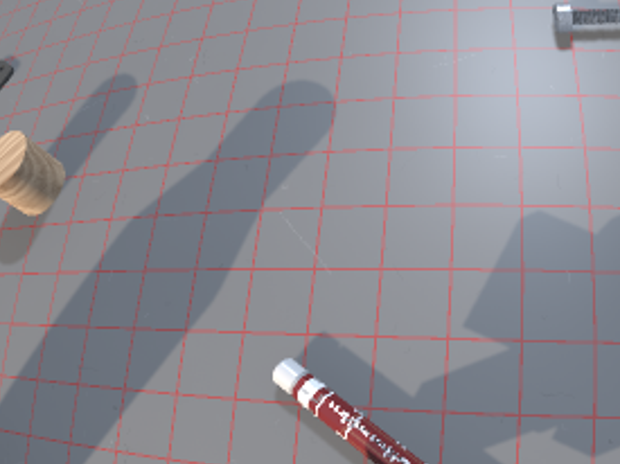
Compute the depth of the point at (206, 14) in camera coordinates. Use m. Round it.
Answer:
0.26 m.
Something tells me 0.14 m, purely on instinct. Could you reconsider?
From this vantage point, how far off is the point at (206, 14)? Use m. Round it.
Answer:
0.26 m.
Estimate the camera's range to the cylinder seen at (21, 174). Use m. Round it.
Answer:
0.22 m.
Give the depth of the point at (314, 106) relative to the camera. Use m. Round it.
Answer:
0.22 m.
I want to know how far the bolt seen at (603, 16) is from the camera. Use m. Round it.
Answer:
0.19 m.
